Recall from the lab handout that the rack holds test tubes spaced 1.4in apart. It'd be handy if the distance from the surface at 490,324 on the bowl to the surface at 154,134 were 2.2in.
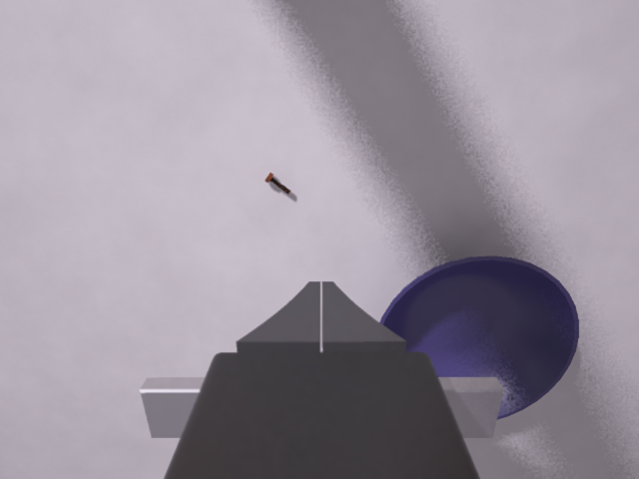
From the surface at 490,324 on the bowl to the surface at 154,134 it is 11.6in.
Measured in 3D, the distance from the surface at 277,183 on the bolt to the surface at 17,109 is 7.1in.
